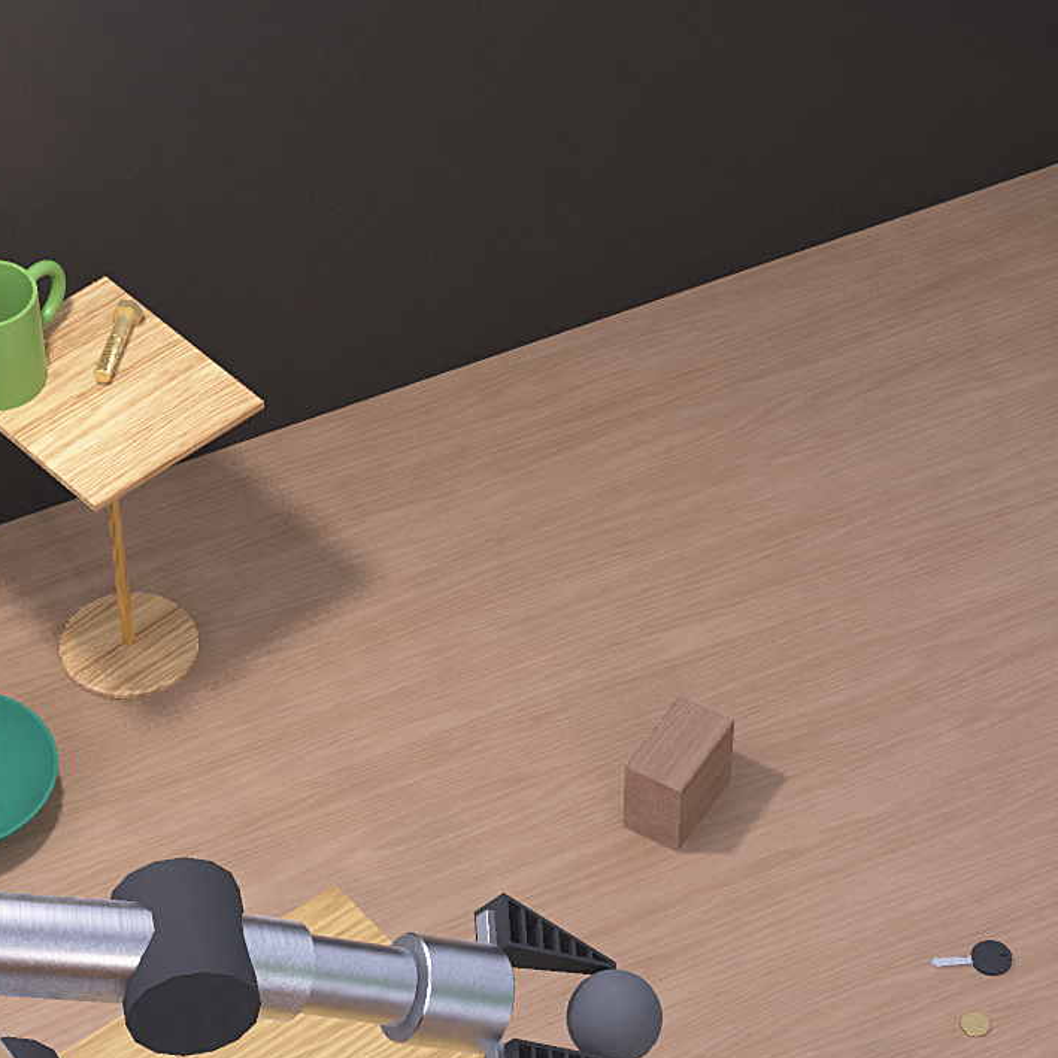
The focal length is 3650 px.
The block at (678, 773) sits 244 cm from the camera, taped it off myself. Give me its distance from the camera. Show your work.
Depth = 244.0 cm (from the question)
Answer: 244.0 cm
